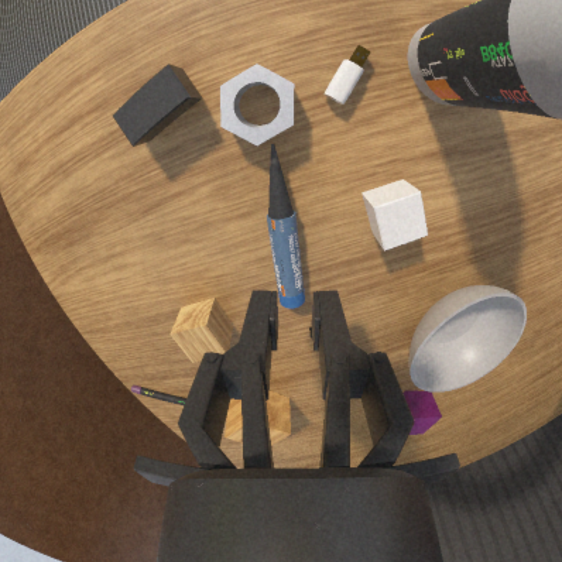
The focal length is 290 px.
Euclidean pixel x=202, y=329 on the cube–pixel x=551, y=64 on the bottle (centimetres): 22.7
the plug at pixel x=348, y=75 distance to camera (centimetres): 12.7
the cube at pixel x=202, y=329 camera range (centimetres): 19.9
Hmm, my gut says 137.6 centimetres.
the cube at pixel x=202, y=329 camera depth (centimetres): 19.9
